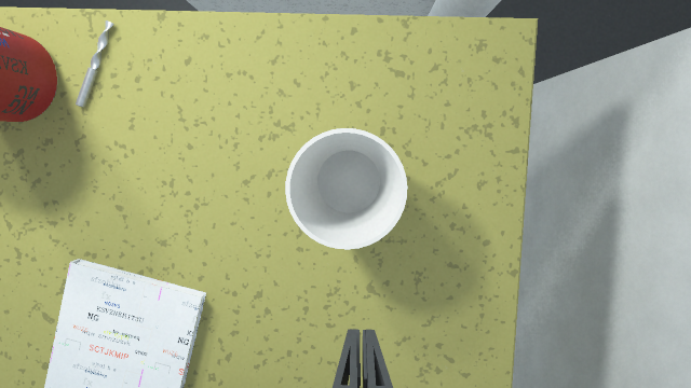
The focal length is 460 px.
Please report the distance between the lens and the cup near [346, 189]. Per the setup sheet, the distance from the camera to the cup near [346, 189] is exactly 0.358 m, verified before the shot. 0.358 m
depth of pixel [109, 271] 0.37 m
